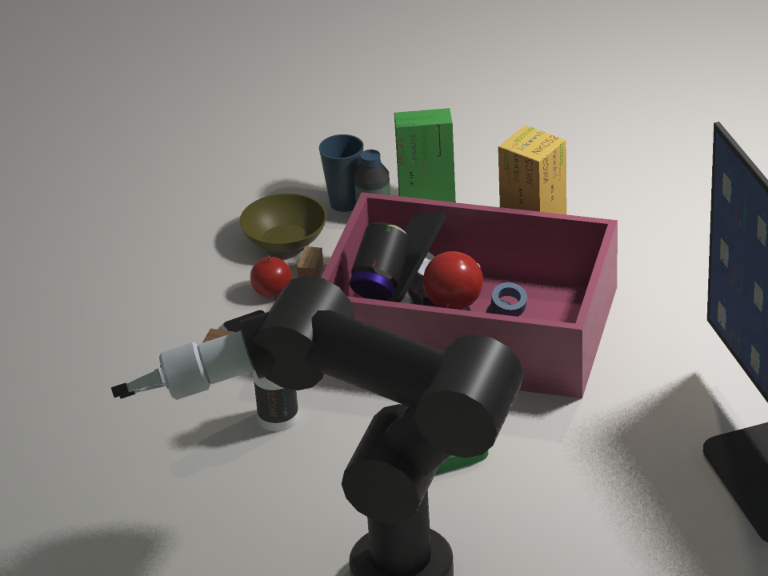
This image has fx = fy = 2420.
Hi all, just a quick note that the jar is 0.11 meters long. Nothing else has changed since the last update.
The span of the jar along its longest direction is 0.11 meters.
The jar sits 3.44 meters from the camera.
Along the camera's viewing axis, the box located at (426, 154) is 3.71 meters out.
